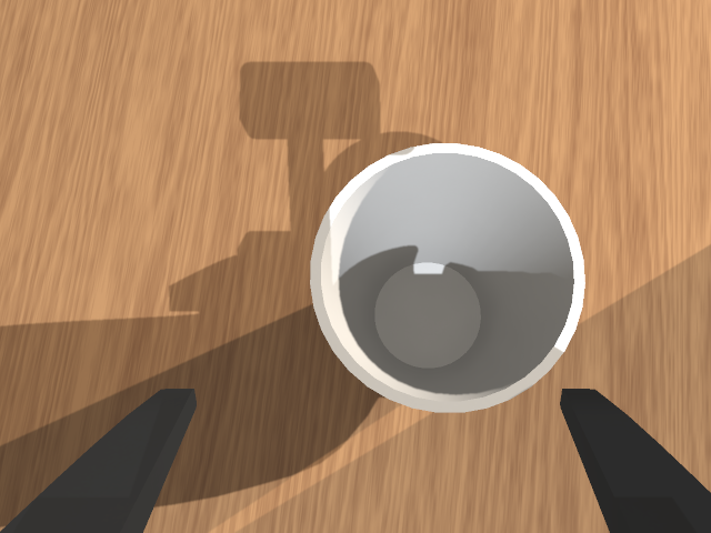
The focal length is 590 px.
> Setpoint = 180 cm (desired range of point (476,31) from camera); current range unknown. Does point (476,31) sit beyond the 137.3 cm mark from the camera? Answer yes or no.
No.
